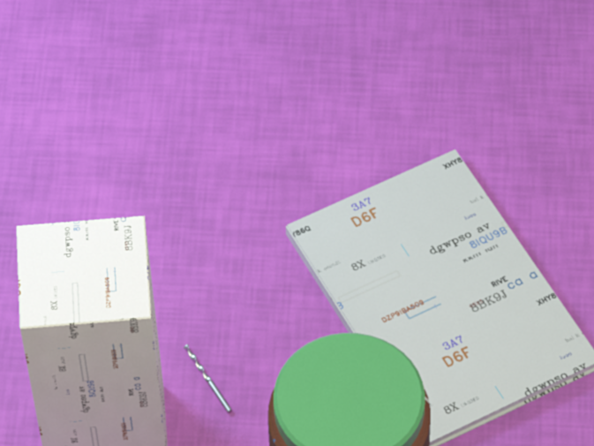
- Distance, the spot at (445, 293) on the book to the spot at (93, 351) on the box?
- 28 cm.
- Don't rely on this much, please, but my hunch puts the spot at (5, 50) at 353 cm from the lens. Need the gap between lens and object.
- 183 cm.
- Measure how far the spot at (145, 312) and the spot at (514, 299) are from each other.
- 30 cm.
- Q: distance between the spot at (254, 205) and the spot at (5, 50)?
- 21 cm.
